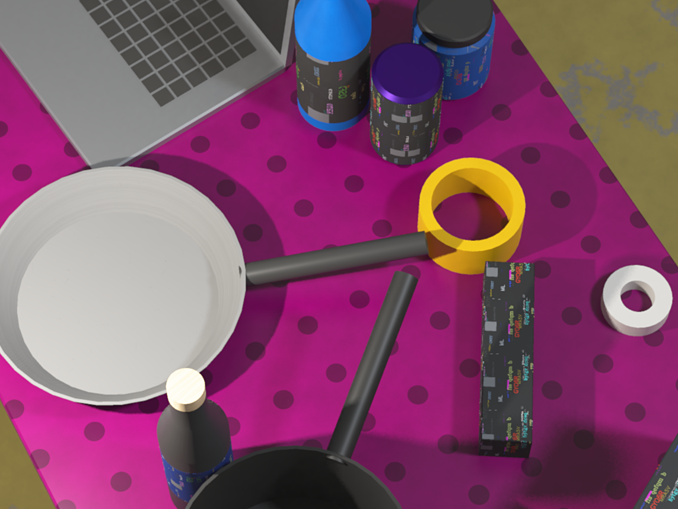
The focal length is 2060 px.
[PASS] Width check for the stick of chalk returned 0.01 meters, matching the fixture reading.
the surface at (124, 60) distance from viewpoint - 2.01 meters.
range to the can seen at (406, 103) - 1.86 meters.
